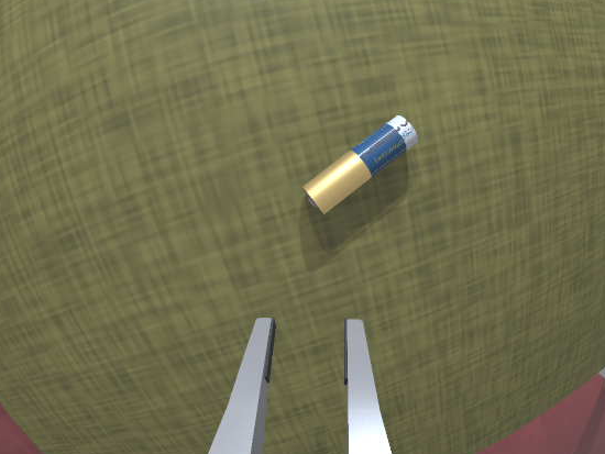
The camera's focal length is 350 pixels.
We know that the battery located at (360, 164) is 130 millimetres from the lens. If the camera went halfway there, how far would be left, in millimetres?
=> That comes to 65 millimetres.
